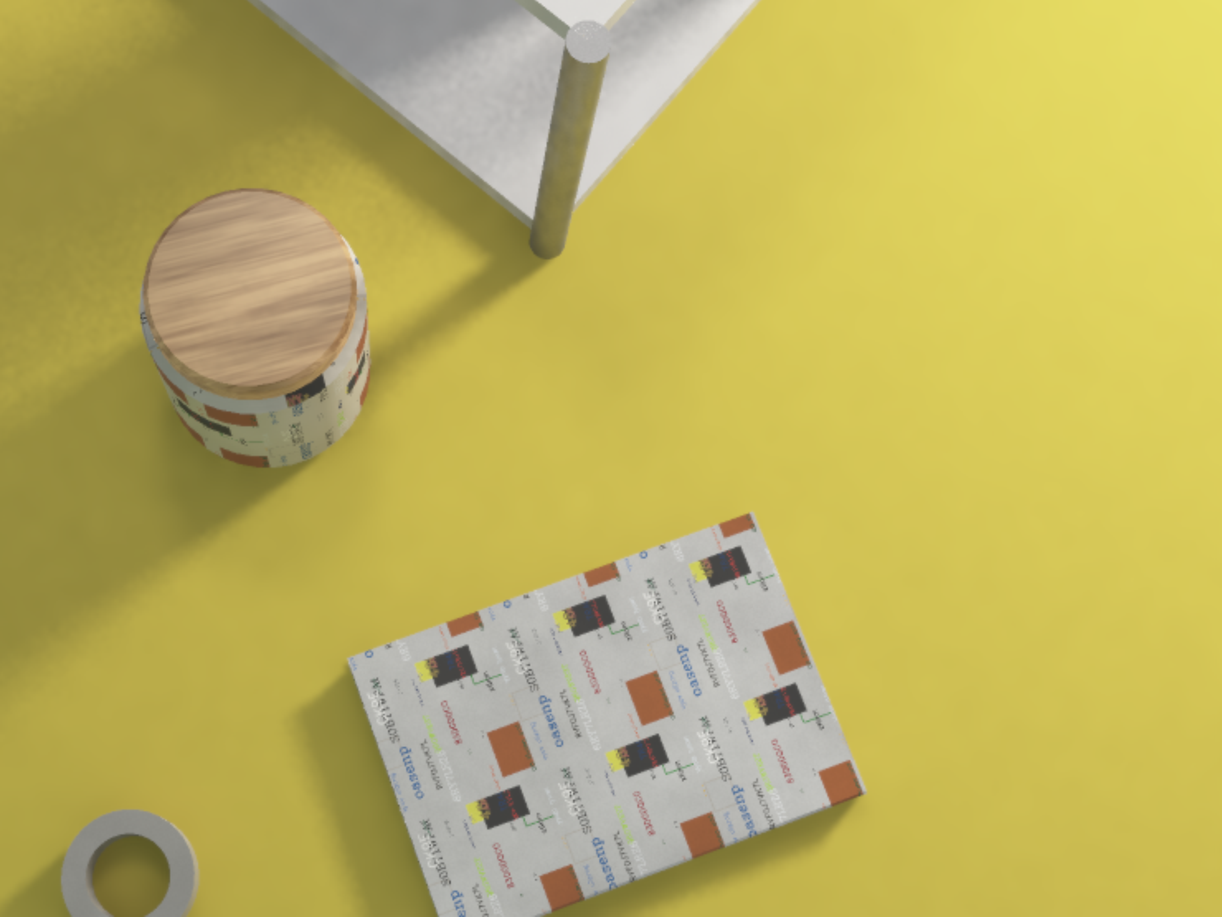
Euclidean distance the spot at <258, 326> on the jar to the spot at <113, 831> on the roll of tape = 20.6 cm.
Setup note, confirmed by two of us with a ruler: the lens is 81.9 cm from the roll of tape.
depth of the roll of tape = 81.9 cm.
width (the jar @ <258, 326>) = 8.1 cm.
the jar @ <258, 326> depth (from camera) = 76.6 cm.
